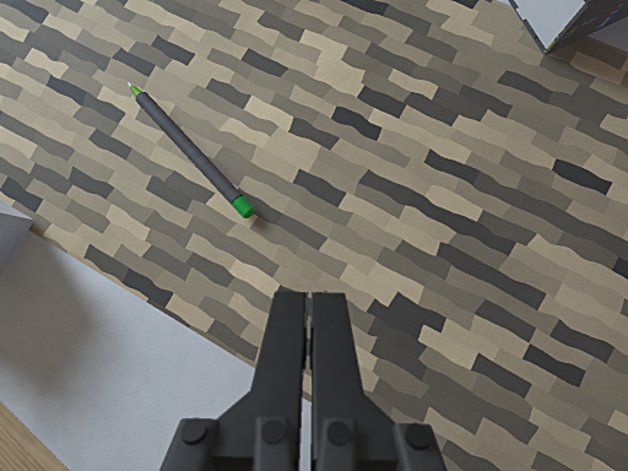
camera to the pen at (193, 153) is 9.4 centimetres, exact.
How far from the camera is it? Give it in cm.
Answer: 9.4
